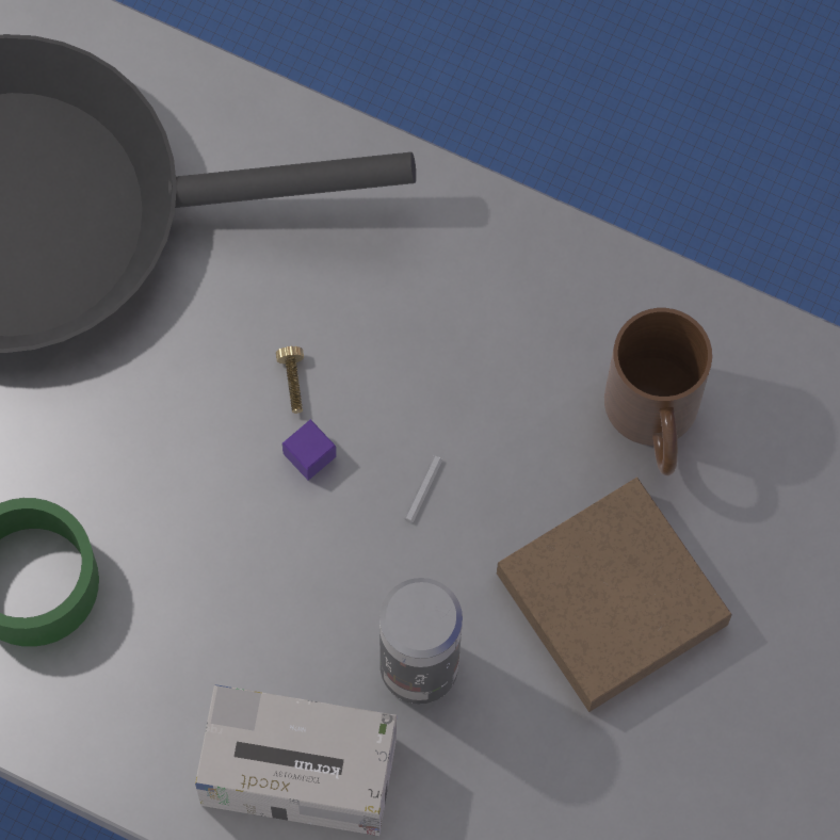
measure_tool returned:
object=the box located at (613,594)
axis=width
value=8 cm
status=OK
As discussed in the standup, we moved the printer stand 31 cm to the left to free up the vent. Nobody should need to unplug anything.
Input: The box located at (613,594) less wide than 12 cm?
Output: Yep
